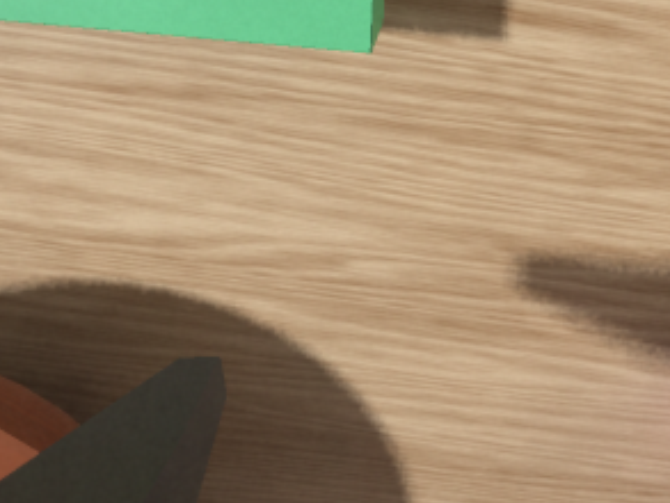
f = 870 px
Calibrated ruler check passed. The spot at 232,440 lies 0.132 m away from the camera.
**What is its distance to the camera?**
0.132 m from the camera.

